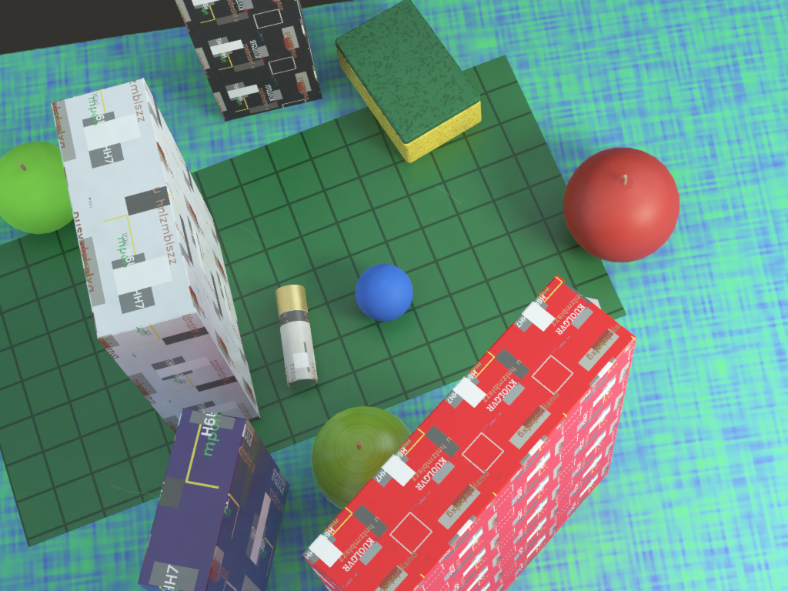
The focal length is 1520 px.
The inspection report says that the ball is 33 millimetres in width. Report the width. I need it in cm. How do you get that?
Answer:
Real size = 3.3 cm, as given
No estimate is needed, so the answer is 3.3 cm.
